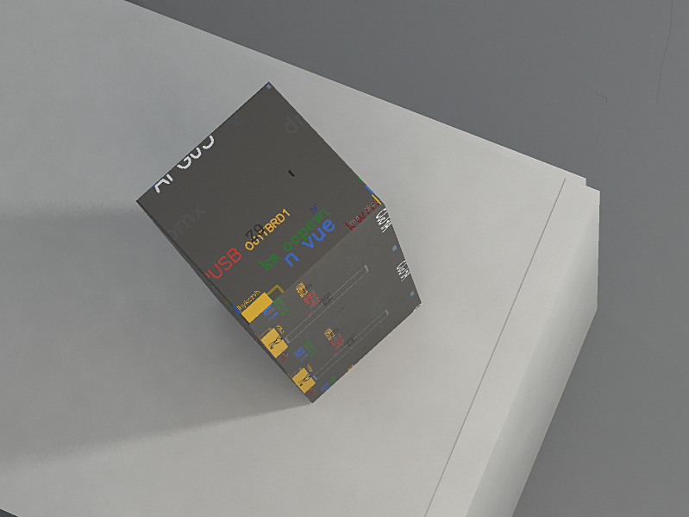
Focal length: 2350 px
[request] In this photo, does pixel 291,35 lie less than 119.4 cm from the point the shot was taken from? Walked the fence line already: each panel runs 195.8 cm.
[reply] Nope.
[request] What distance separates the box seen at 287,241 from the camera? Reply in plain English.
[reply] Approximately 91.7 cm.
